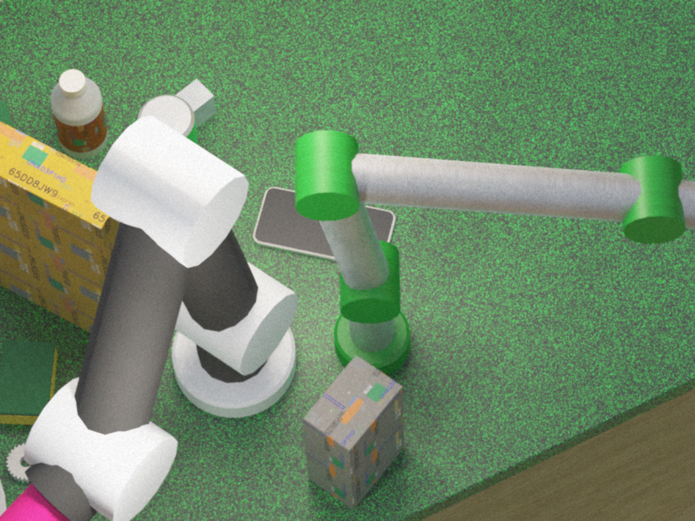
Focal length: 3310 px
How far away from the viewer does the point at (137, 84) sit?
4 m
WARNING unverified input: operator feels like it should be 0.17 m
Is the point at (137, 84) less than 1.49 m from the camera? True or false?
false
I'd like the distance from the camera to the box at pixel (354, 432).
3.61 m
